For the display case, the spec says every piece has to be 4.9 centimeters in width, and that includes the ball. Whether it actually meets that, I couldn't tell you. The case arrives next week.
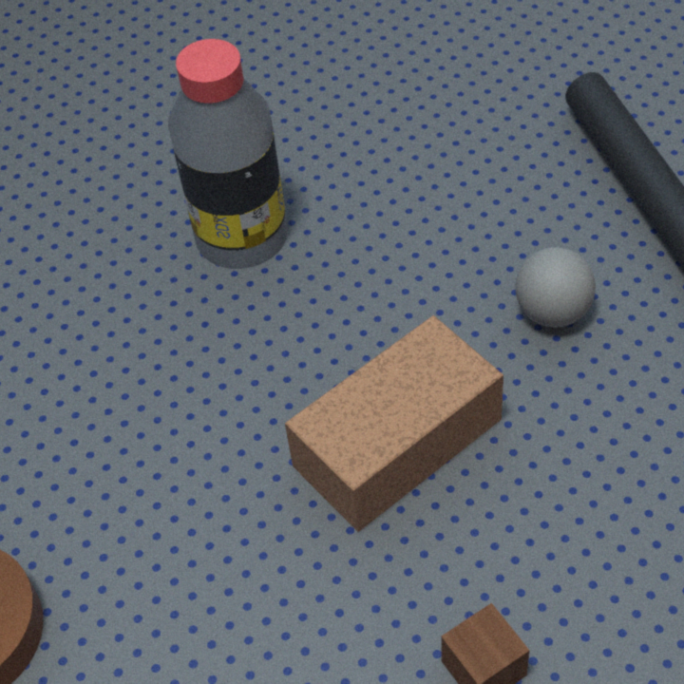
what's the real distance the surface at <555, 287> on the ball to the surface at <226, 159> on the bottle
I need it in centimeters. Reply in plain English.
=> Measured point to point, the surface at <555, 287> on the ball and the surface at <226, 159> on the bottle are 17 centimeters apart.
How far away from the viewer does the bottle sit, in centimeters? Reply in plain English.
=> Relative to the camera, the bottle sits at a depth of 63.4 centimeters.
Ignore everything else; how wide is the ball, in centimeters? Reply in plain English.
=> The width across the ball works out to 3.9 centimeters.
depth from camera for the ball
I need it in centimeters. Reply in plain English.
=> The z-distance from the camera to the ball is 63.9 centimeters.
